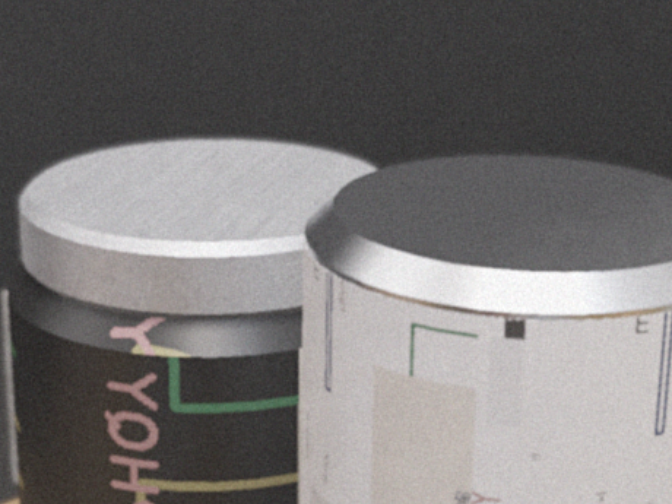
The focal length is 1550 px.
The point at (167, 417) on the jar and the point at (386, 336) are 9 cm apart.
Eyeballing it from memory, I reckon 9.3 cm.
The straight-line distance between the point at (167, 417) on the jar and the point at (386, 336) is 9 cm.
